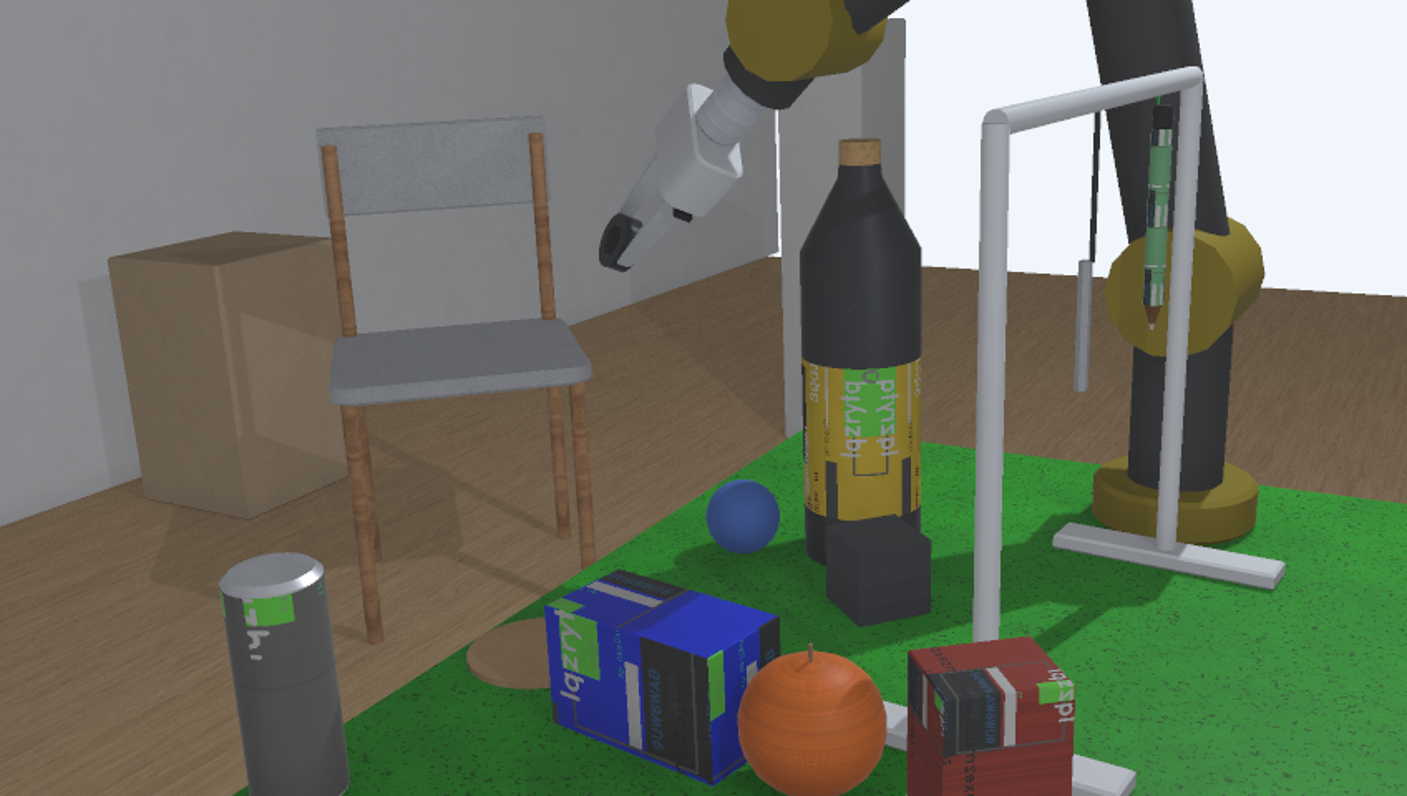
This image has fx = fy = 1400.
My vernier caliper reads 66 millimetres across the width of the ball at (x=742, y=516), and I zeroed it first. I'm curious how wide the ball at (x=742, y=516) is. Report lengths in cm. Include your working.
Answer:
Actual size = 6.6 cm (your figure)
There's nothing to calculate: the width is 6.6 cm.
